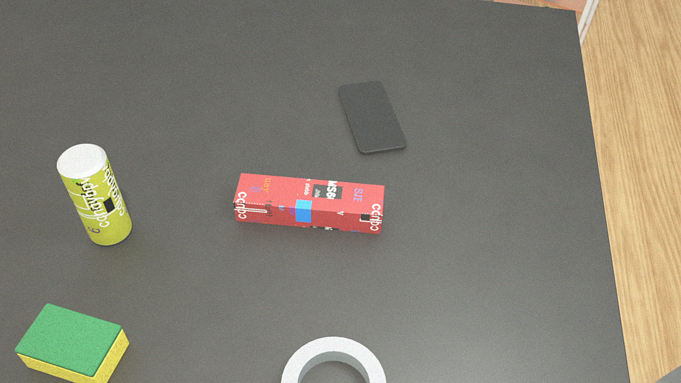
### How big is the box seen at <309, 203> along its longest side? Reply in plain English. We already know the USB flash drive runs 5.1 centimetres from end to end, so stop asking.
Around 18.6 centimetres, longest side.

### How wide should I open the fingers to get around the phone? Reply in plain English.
Just about 7.3 centimetres.

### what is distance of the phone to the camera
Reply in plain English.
The phone sits about 93.5 centimetres away.

